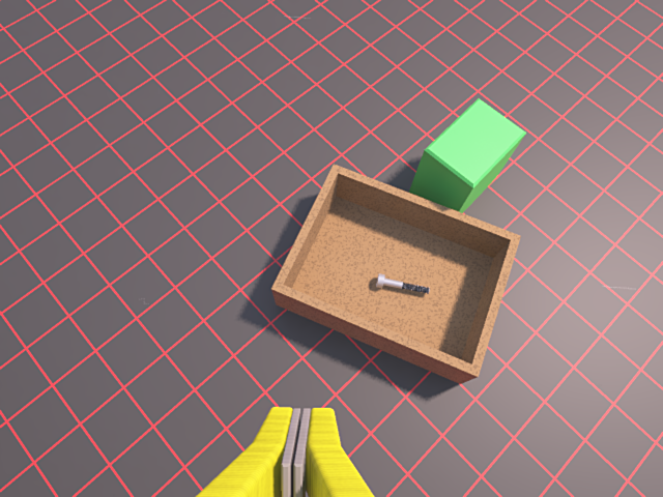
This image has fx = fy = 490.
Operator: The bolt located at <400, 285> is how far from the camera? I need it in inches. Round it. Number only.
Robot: 10
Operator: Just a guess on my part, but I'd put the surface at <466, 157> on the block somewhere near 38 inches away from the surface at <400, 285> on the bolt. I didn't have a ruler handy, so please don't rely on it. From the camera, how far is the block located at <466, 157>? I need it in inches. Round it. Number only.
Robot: 10
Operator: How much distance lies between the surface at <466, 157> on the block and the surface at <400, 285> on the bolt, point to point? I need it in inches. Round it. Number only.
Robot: 3
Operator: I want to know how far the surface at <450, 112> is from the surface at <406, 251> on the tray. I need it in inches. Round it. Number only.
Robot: 4
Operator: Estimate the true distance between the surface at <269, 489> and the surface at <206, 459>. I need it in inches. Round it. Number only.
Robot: 6
